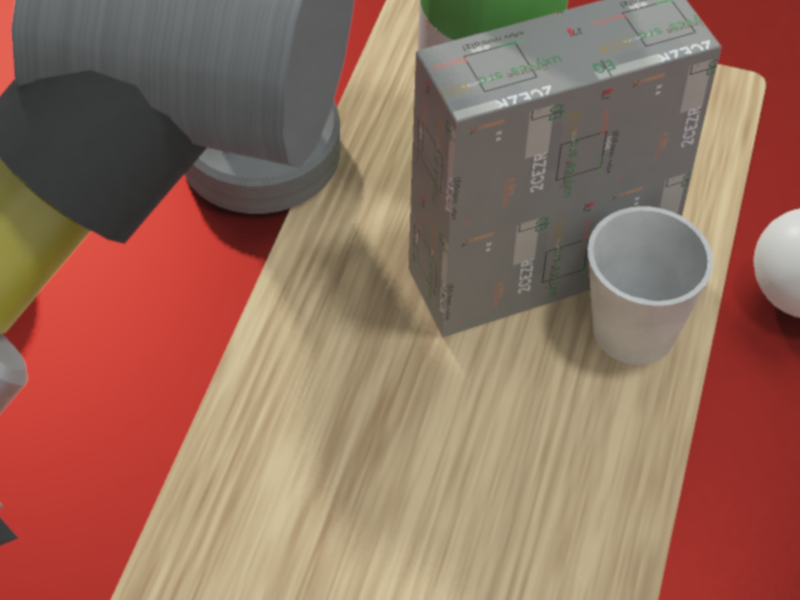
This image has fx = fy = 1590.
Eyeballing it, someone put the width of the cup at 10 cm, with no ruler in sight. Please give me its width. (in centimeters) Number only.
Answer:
7.2
